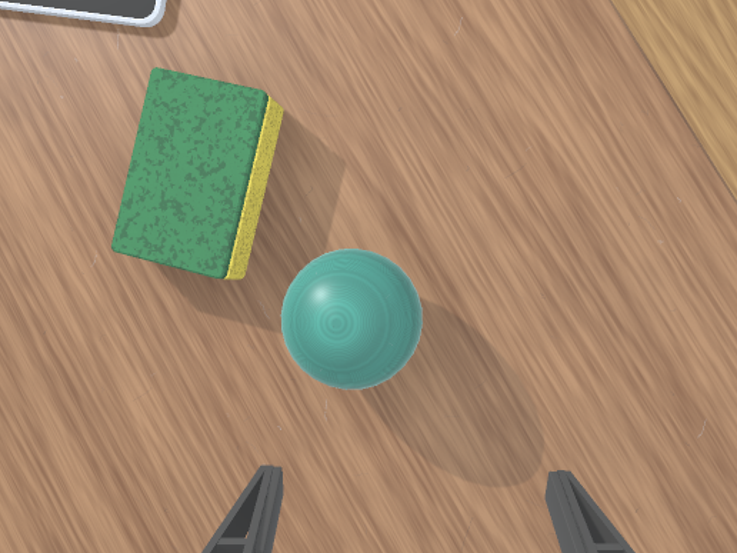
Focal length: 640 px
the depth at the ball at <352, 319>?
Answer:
0.272 metres
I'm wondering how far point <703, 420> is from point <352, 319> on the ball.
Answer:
0.182 metres
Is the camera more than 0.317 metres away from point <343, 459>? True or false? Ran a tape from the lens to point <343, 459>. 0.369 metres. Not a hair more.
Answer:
True
